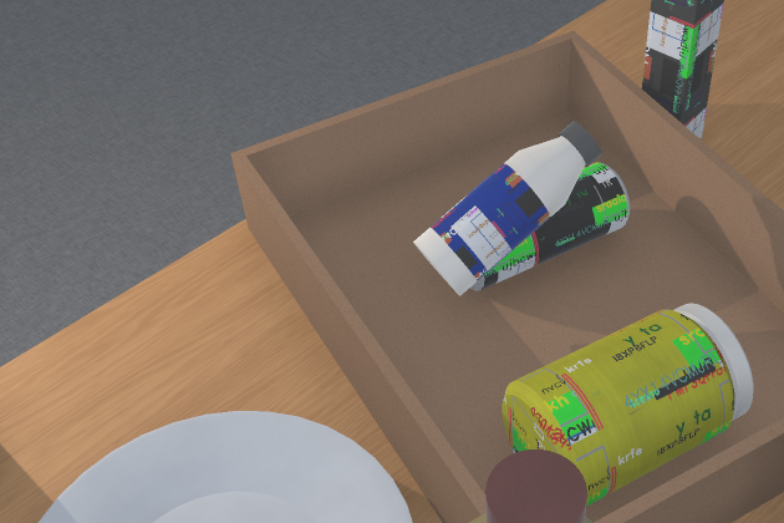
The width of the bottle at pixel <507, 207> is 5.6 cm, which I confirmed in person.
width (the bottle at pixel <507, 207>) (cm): 5.6
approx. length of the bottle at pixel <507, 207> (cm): 16.7
